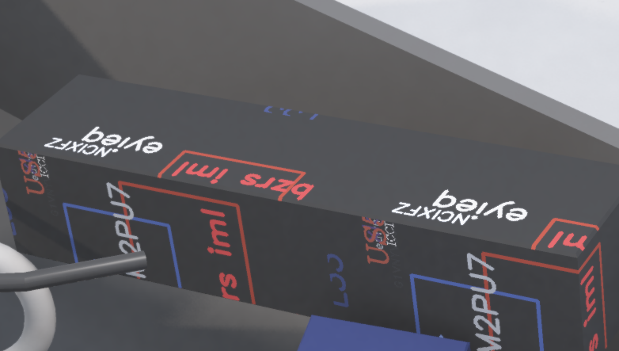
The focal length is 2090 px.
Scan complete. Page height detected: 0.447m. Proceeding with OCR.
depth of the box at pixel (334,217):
0.575m.
